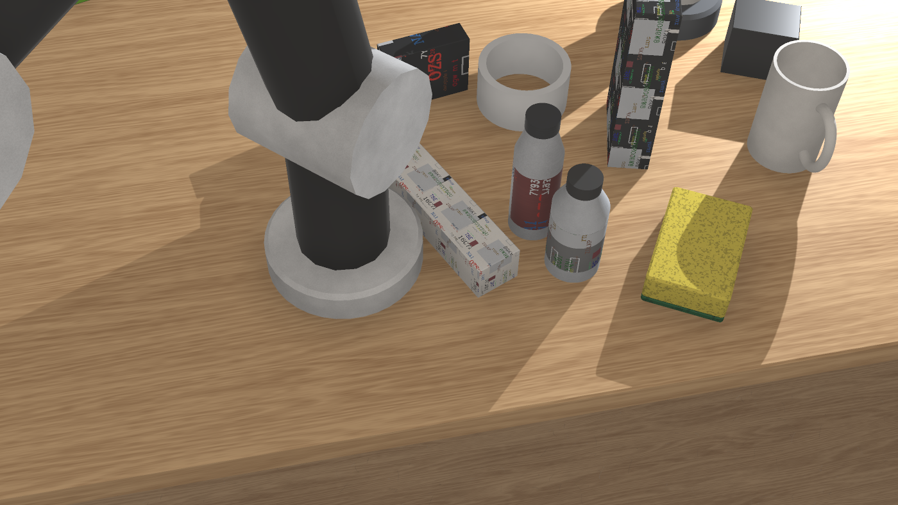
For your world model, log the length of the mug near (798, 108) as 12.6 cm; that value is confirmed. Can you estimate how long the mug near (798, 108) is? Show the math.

True size ≈ 12.6 cm (from the question)
So the length is 12.6 cm.
